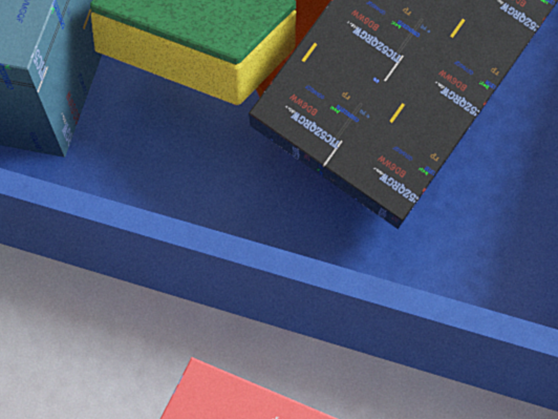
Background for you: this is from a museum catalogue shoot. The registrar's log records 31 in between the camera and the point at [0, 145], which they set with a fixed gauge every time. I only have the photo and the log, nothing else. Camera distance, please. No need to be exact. 31 in
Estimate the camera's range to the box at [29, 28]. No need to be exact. 28 in
